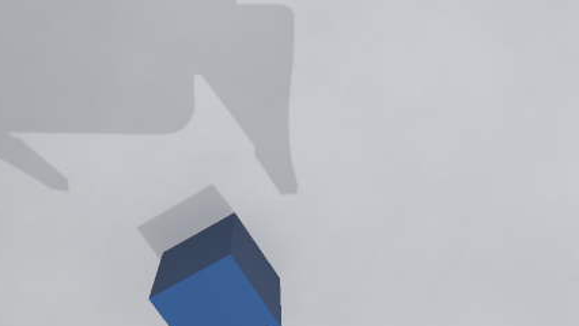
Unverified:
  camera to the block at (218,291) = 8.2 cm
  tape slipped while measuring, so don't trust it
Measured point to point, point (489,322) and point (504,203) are 4.8 cm apart.
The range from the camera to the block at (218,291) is 21.1 cm.
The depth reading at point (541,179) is 23.4 cm.
